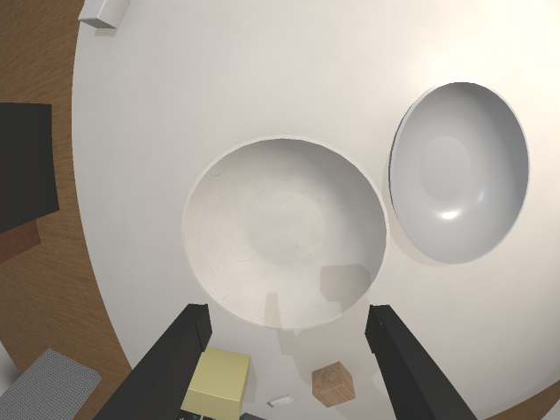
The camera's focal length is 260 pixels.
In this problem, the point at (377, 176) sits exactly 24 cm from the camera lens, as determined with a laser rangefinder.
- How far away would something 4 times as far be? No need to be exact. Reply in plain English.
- That comes to 96 cm.
